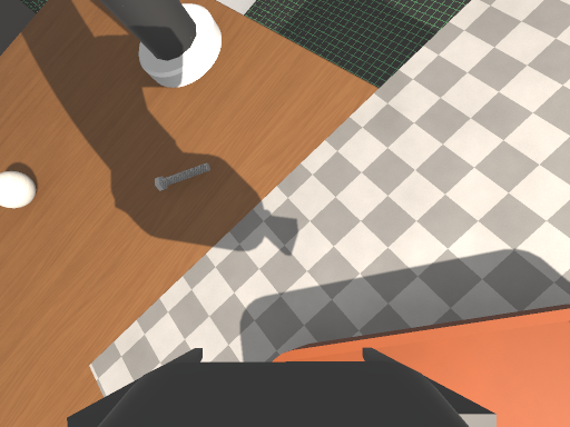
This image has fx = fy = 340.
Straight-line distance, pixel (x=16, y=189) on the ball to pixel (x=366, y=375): 15.8 inches.
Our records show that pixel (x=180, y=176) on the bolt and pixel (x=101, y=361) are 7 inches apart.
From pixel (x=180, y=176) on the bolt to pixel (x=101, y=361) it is 7 inches.
